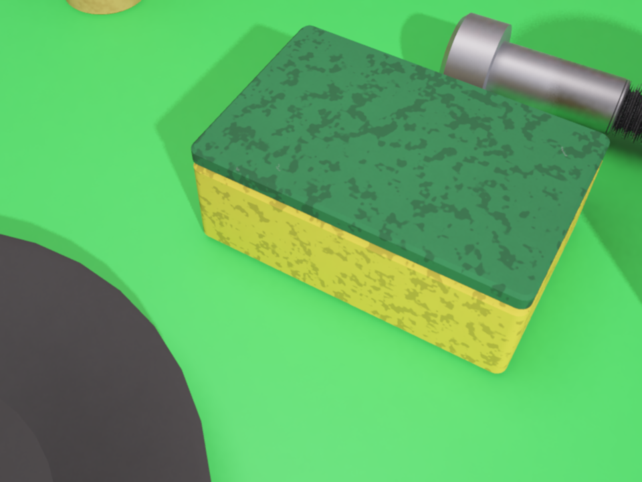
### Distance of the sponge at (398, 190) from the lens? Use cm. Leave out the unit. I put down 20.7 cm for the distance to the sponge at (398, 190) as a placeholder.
21.4

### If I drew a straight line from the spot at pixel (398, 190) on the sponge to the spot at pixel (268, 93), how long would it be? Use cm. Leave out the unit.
5.2

